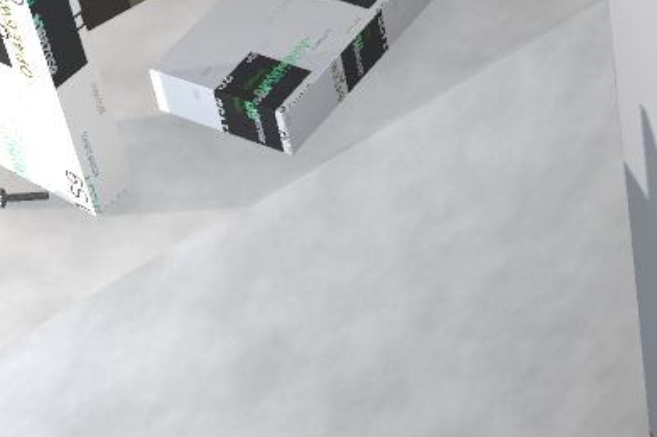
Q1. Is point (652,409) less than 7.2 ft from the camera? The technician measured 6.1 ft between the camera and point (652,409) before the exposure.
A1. yes

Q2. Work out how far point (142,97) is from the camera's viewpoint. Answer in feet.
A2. It's 3.9 ft away.

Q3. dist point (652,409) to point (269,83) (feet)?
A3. Straight line: 2.7 ft.

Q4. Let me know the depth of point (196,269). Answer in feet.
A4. That's 3.6 ft.

